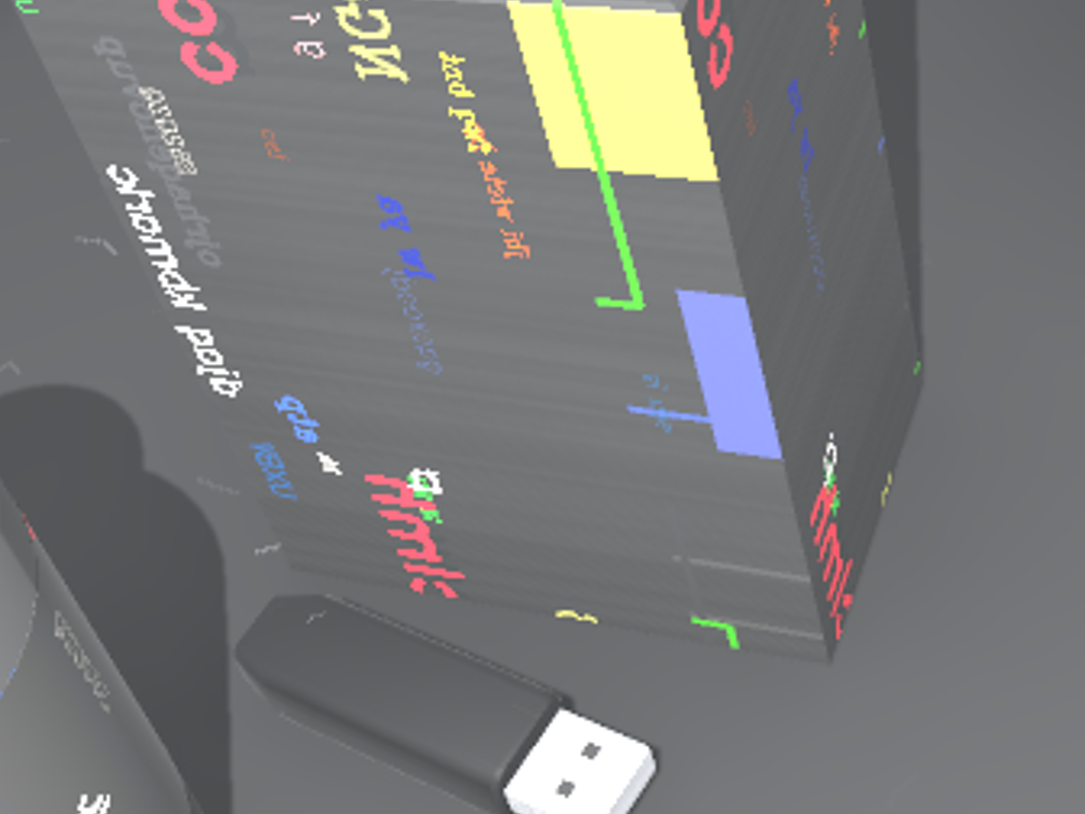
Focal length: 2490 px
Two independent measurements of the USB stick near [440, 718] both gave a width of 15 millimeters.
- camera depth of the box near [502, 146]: 234 millimeters
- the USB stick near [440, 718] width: 15 millimeters
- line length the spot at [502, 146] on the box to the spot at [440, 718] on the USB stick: 77 millimeters
